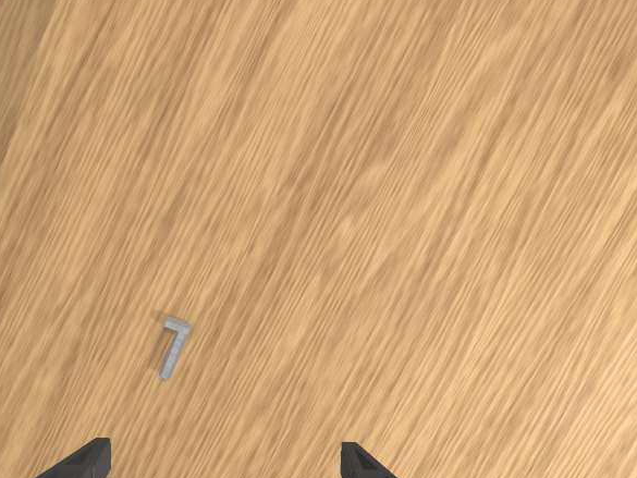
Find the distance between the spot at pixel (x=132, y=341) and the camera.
0.276 metres
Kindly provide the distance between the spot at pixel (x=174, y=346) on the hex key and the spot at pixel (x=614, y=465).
0.304 metres
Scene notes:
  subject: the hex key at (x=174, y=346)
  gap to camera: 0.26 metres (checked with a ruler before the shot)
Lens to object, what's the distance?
0.26 metres
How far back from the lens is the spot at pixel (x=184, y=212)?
0.259 metres
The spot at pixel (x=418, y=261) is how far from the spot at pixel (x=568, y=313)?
0.099 metres
